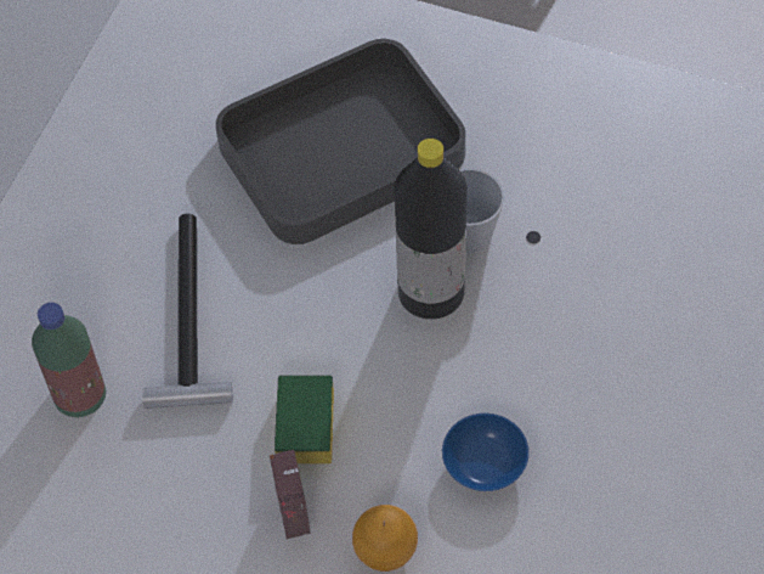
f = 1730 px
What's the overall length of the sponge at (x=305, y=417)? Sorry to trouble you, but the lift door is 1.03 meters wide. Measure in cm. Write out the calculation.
Depth ~ 213.6 cm
Edge pixels: (304, 375), (304, 463)
Apparent size = 463 - 375 = 88 px
Physical size = depth * apparent size / focal length = 213.6 * 88 / 1730 = 10.9 cm
